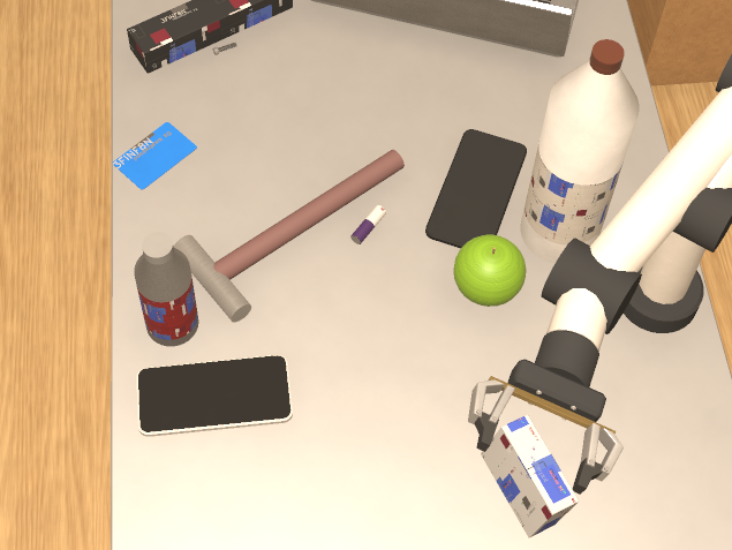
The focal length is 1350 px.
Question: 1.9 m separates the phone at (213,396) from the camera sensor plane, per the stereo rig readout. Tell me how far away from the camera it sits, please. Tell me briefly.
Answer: 1.9 m, as you mentioned.

